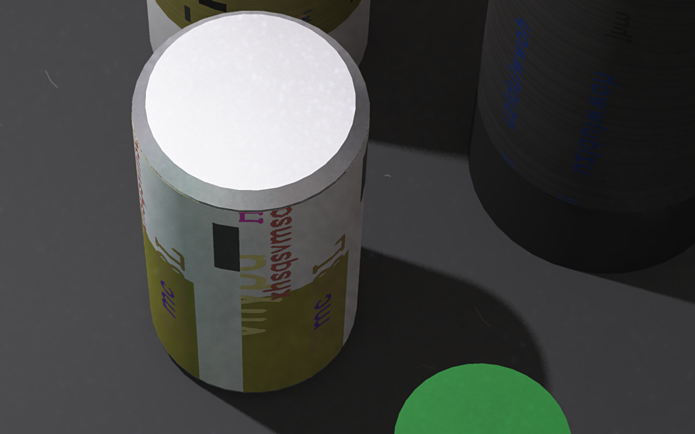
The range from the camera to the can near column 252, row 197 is 61.2 centimetres.
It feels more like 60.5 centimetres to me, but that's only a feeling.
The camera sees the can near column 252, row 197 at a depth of 61.2 centimetres.
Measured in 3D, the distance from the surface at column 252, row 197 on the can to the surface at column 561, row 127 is 11.2 centimetres.
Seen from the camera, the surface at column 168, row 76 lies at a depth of 62.9 centimetres.
